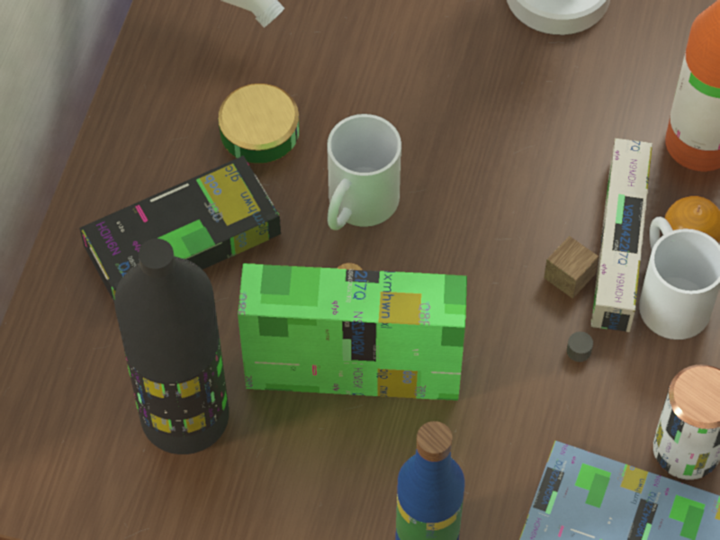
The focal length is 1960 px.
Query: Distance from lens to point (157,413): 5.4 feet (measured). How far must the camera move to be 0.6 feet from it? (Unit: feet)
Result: That would be 4.8 feet.
